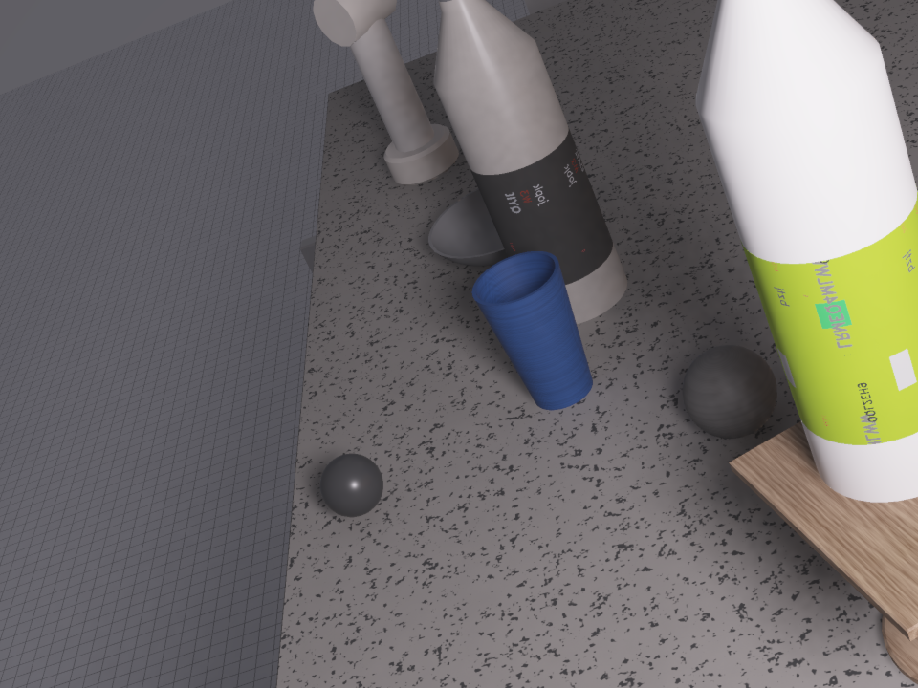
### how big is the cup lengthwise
about 5 in

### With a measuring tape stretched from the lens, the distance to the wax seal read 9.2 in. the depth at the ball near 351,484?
about 45.6 in

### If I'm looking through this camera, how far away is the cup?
about 45.5 in

